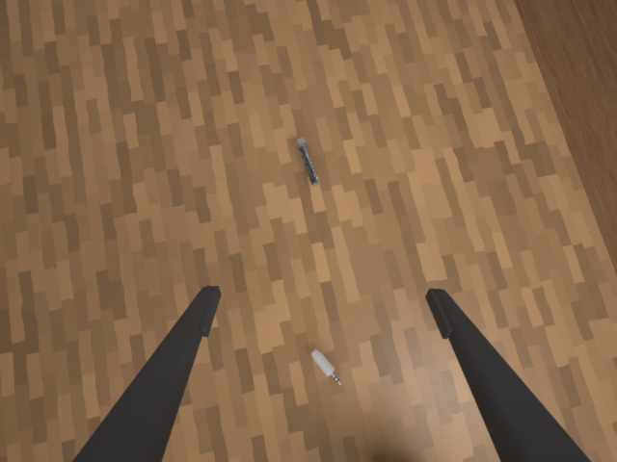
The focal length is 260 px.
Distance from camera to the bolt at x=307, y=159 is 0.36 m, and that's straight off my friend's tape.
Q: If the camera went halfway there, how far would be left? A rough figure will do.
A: It works out to 0.18 m.
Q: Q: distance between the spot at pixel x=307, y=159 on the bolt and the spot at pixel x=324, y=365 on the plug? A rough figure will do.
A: I get 0.27 m.
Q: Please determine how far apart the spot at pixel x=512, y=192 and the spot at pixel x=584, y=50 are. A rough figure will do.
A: I get 2.56 m.
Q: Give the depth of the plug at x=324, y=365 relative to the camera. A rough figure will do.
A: That's 0.32 m.
